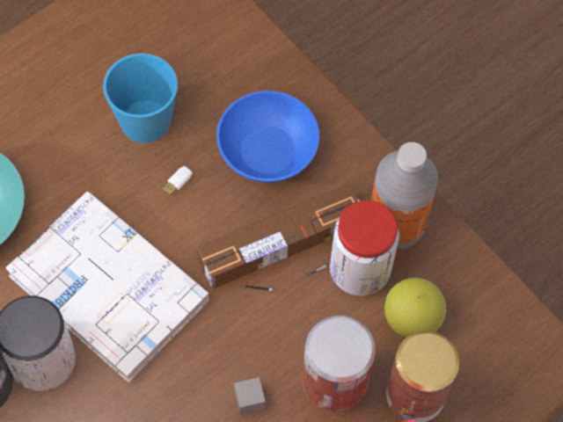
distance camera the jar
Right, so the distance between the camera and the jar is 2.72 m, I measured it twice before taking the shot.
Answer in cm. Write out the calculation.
Distance = 272.0 cm, as given
No estimate is needed, so the answer is 272.0 cm.
